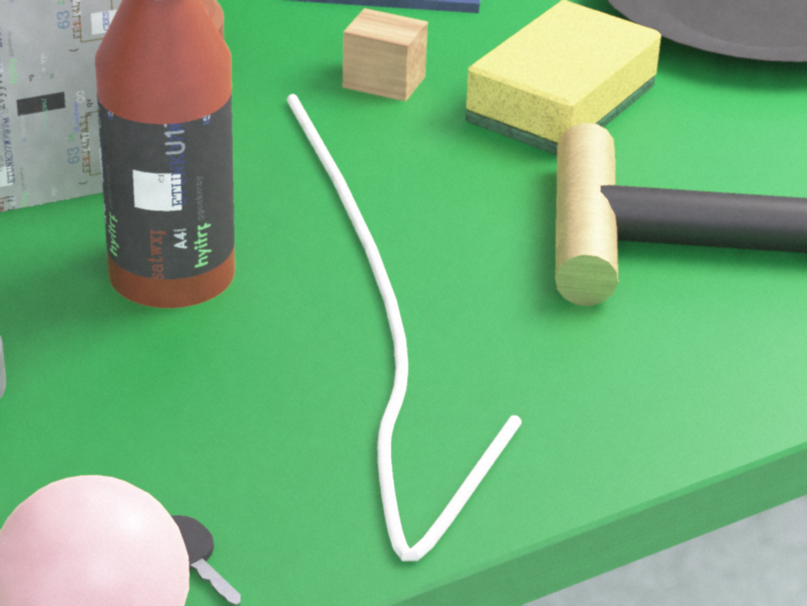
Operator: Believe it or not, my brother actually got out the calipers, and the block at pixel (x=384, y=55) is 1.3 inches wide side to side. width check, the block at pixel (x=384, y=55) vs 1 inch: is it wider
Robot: yes
